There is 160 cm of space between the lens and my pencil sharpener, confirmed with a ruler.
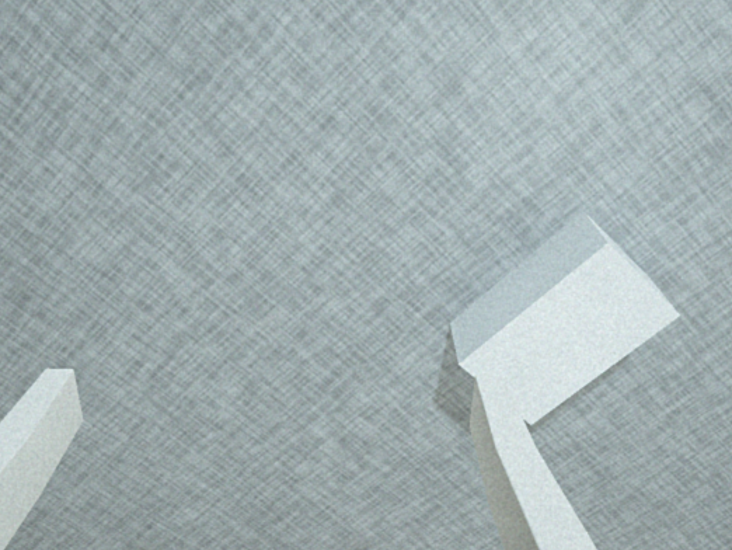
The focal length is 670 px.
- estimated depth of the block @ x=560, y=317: 32.1 cm
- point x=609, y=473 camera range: 41.7 cm
